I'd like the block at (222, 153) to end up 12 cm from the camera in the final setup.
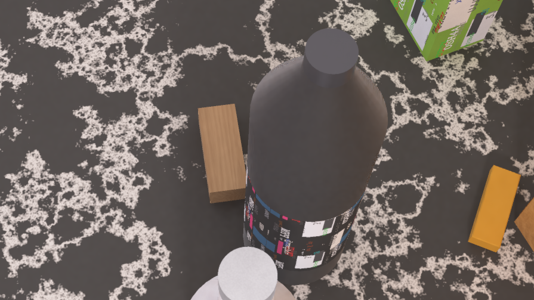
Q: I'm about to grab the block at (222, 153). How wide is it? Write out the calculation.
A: Depth ~ 78.0 cm
Edge pixels: (203, 156), (241, 150)
Span in the image = sqrt((241 - 203)**2 + (156 - 150)**2) = 38 px
Focal length ~ 890 px
Real span = depth * span in the image / focal length = 78.0 * 38 / 890 = 3.3 cm
